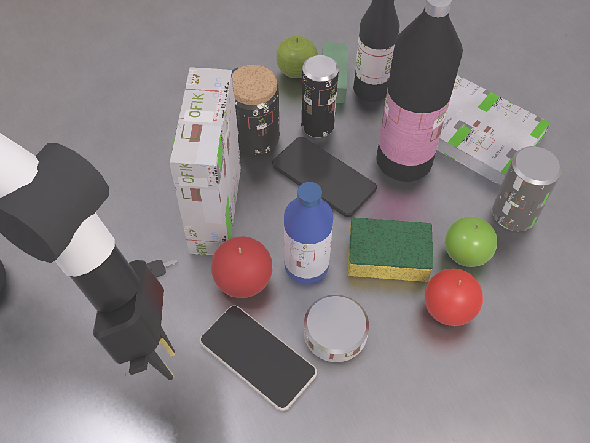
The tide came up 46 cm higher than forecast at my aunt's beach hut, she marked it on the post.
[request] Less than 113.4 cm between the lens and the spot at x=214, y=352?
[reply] yes
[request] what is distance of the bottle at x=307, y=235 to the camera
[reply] 91.2 cm
